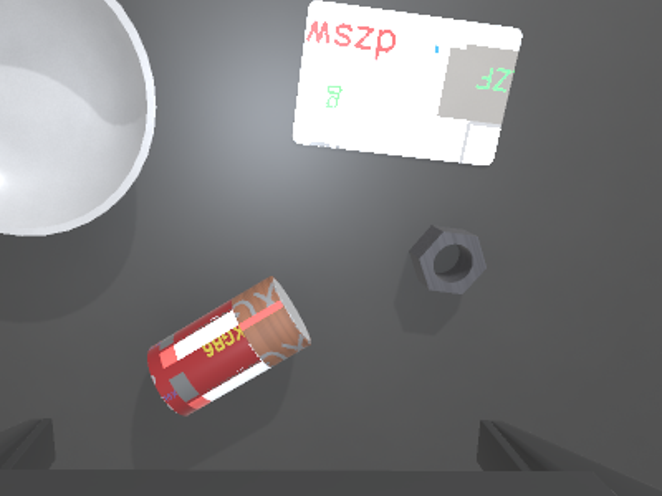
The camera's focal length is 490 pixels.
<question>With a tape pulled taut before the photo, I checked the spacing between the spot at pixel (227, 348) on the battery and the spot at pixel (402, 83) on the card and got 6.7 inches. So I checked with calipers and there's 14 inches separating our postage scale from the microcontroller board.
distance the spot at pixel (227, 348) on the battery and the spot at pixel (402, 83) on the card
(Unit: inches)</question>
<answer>6.7 inches</answer>
